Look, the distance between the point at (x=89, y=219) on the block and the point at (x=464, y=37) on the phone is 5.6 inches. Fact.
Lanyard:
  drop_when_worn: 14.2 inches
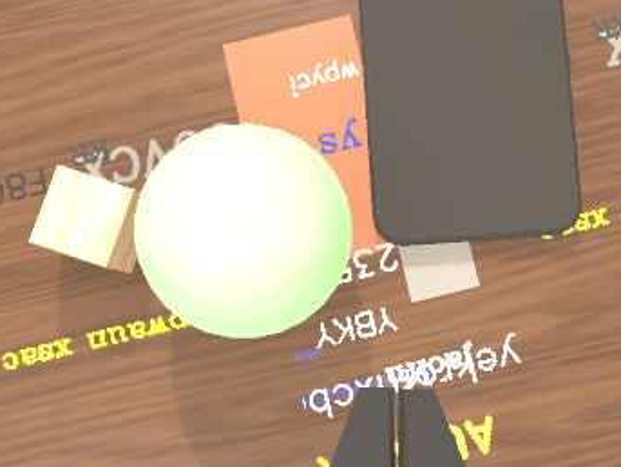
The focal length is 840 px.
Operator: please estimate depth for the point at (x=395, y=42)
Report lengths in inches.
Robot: Around 11.7 inches.
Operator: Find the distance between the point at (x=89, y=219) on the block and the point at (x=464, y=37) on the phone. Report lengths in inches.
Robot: 5.6 inches.
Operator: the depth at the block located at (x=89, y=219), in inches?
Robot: Around 11.1 inches.
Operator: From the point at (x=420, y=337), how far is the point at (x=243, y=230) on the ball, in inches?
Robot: Around 3.5 inches.
